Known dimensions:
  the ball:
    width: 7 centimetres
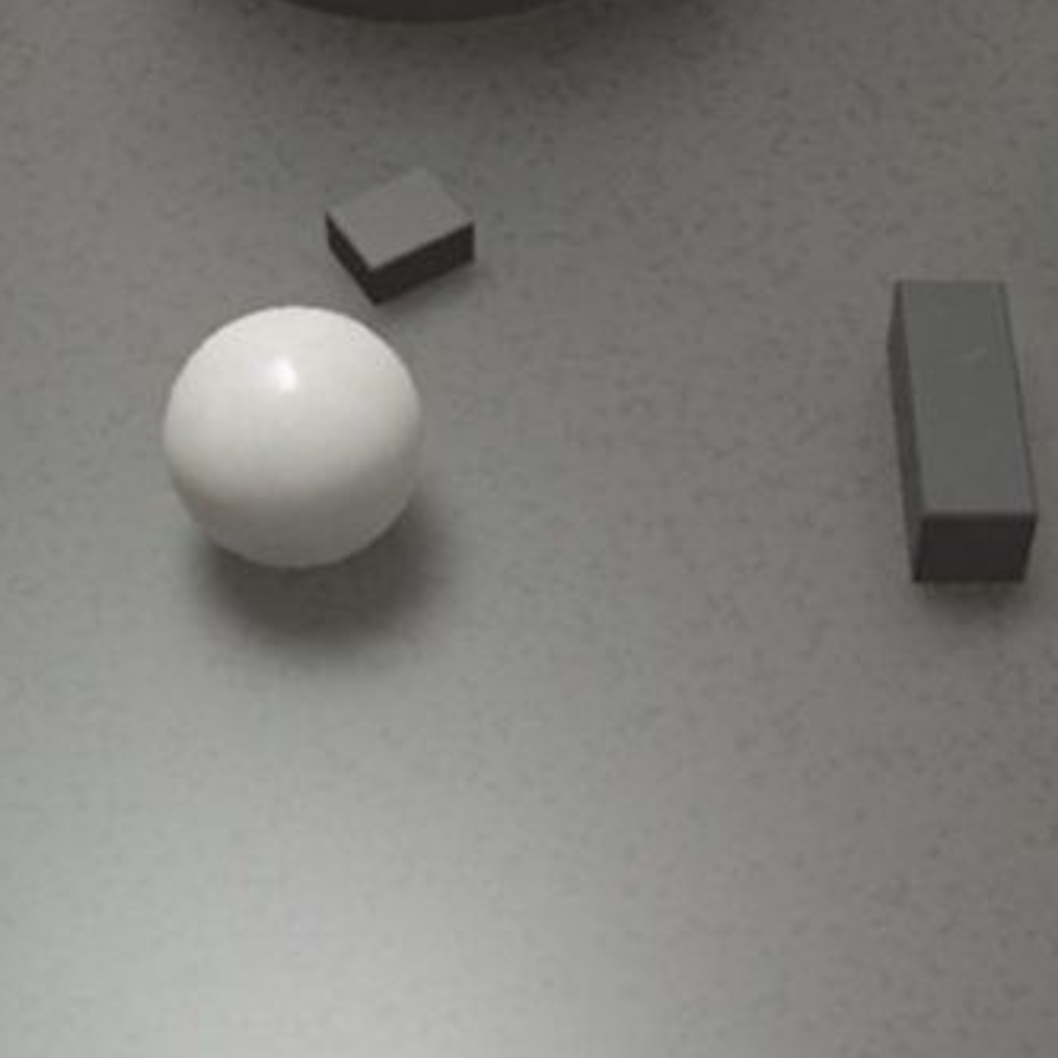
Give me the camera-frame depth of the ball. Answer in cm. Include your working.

Actual span = 7.0 cm (given)
Edges: (167, 438), (422, 438)
Span in pixels = 422 - 167 = 255 px
Focal length ~ 2680 px
Distance from the camera = focal length * actual span / span in pixels = 2680 * 7.0 / 255 = 73.6 cm
